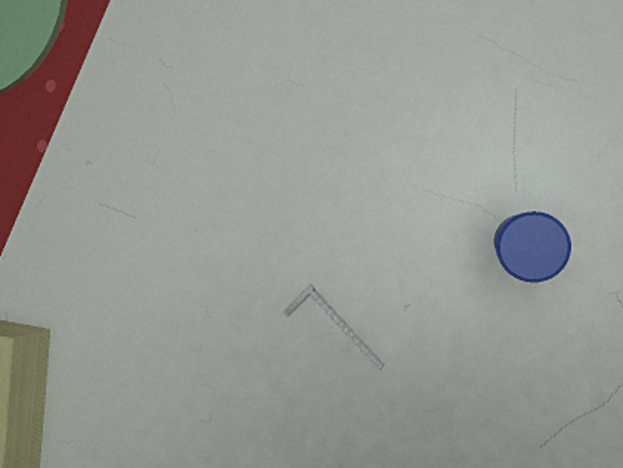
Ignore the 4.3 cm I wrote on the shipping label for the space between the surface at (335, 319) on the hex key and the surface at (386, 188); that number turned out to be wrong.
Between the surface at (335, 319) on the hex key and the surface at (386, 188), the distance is 5.7 cm.
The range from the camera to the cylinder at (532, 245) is 17.2 cm.
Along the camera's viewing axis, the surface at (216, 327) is 26.5 cm out.
